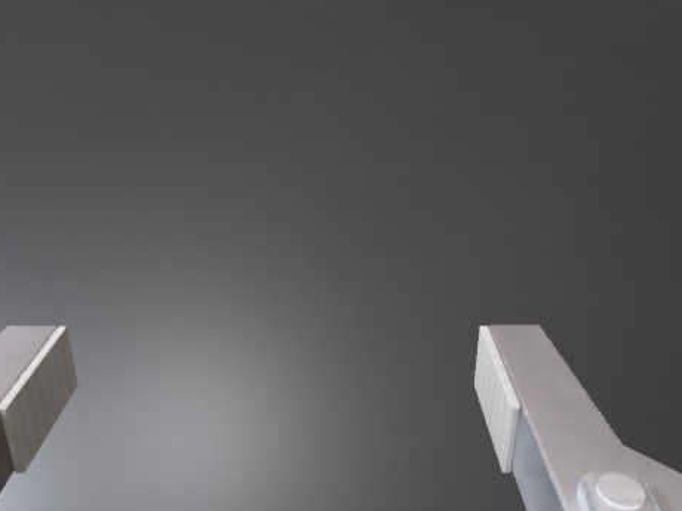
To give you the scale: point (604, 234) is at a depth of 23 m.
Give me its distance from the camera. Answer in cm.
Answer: Roughly 23 cm. The 23 m figure must have the wrong number or unit.
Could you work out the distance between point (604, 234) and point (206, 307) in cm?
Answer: Straight line: 13.9 cm.
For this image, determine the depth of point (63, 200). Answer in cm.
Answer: Somewhere near 22.7 cm.
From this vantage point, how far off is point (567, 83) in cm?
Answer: About 27.2 cm.
